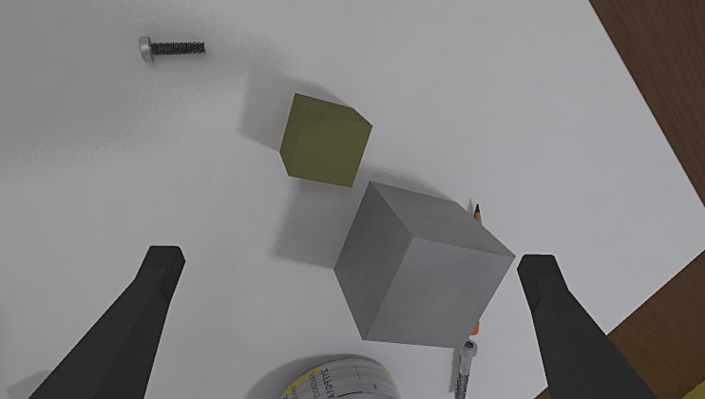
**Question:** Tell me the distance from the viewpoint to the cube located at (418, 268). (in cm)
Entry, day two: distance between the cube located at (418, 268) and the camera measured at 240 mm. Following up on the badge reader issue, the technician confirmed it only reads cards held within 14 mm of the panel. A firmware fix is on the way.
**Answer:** 24 cm

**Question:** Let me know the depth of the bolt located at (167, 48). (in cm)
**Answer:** Roughly 21.5 cm

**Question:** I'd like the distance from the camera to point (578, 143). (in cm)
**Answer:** Roughly 33 cm

